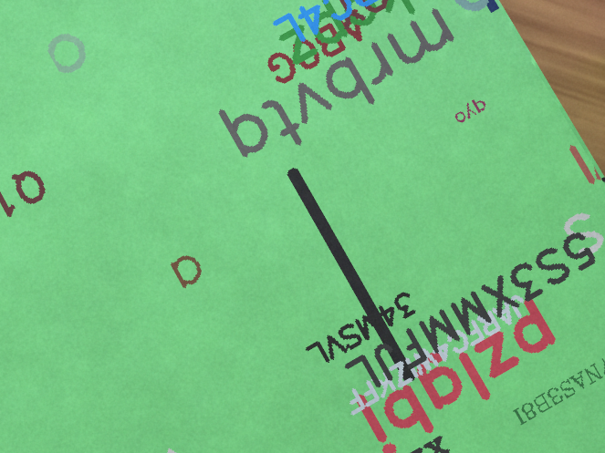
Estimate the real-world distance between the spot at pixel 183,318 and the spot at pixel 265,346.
Around 1.7 cm, point to point.
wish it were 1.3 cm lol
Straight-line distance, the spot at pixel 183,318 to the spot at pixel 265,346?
Somewhere around 1.7 cm.
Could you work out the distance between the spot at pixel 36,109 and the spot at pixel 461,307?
approx 9.5 cm
